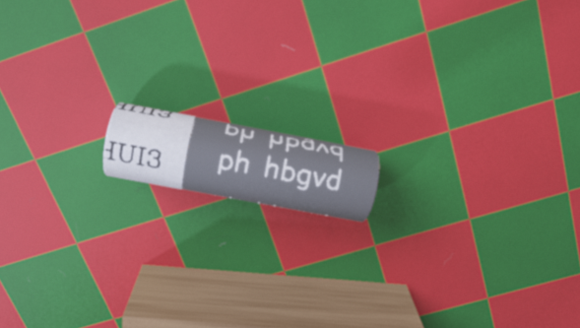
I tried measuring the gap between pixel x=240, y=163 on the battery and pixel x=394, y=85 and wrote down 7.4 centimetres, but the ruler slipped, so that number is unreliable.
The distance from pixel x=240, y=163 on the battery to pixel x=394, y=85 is 4.5 centimetres.
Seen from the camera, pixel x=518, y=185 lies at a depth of 16.2 centimetres.
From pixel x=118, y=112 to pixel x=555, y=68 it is 10.8 centimetres.
